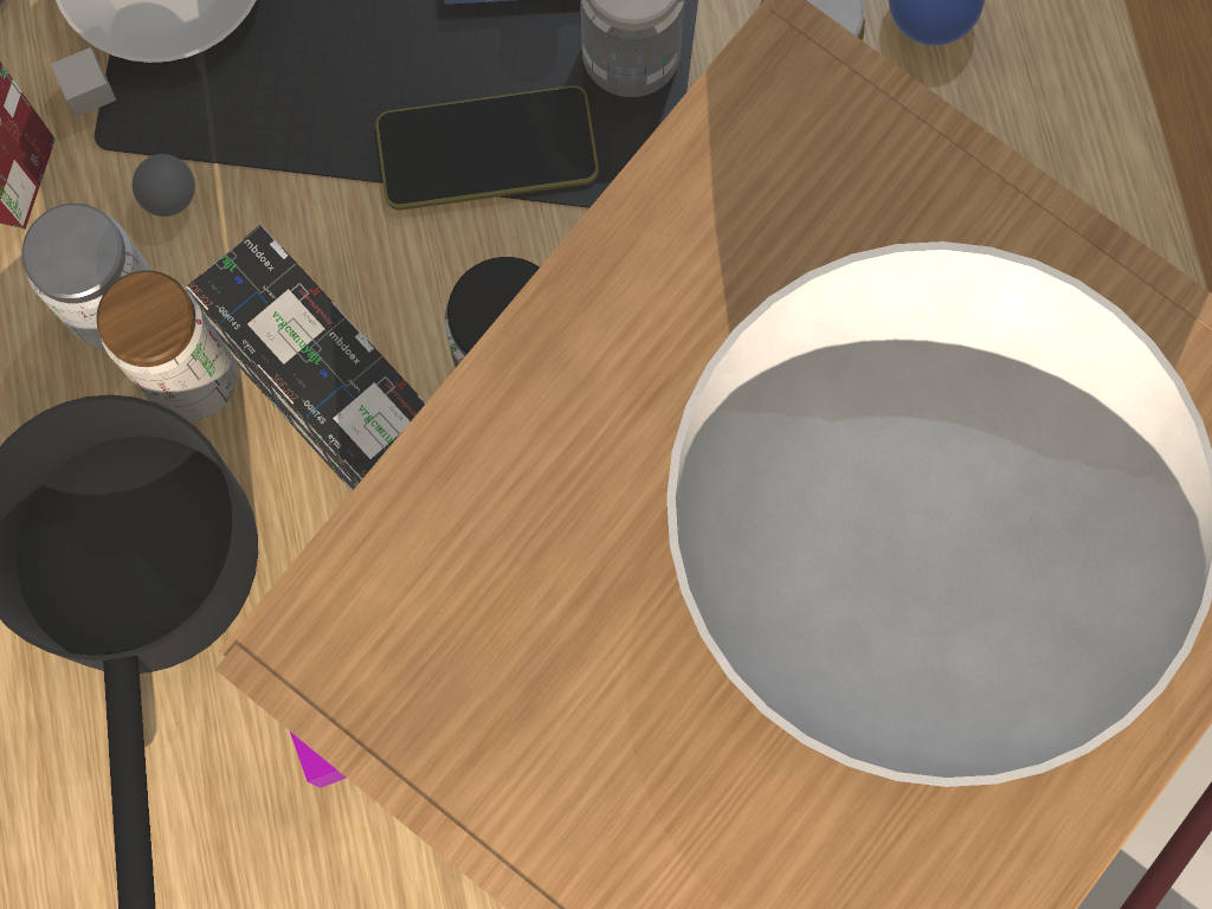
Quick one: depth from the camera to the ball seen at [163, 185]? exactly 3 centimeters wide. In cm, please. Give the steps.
Real size = 3.0 cm (as stated)
Opposite edges: (135, 171), (191, 199)
Apparent size = √((191 - 135)² + (199 - 171)²) = 63 px
Focal length ≈ 2050 px
Depth = focal length × real size / apparent size = 2050 × 3.0 / 63 = 97.6 cm
